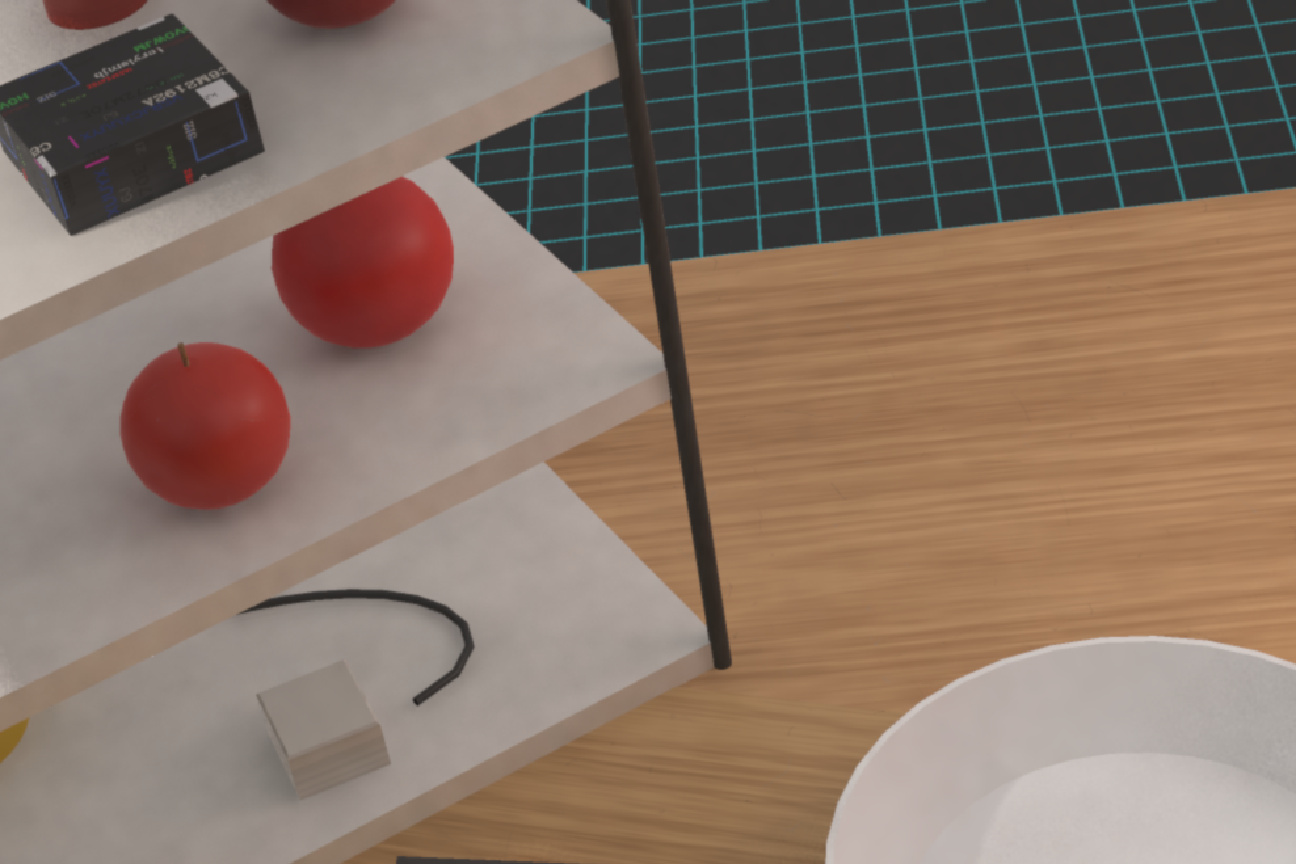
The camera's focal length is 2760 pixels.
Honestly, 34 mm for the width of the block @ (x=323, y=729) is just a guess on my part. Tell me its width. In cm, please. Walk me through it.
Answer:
Distance ≈ 118.1 cm
Edge pixels: (275, 748), (371, 709)
Span in pixels = √((371 - 275)² + (748 - 709)²) = 104 px
Actual span = distance · span in pixels / focal length = 118.1 · 104 / 2760 = 4.5 cm
